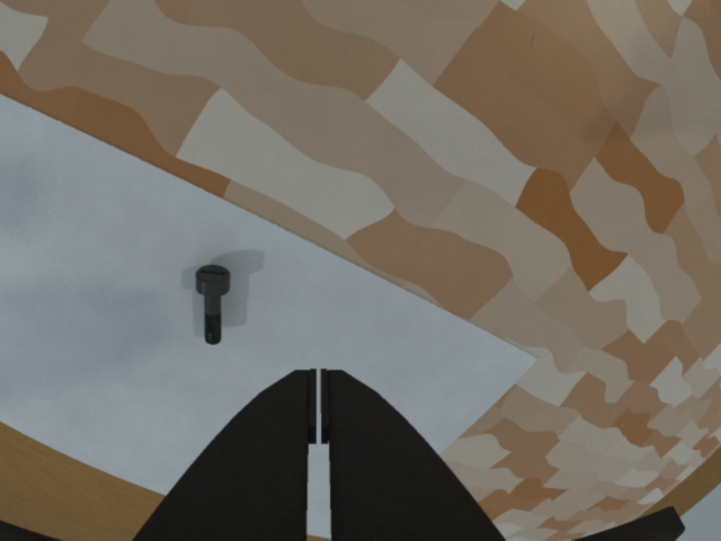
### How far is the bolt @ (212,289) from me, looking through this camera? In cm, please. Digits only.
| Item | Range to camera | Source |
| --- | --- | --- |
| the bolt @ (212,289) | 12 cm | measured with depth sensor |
12

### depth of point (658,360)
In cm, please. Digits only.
19

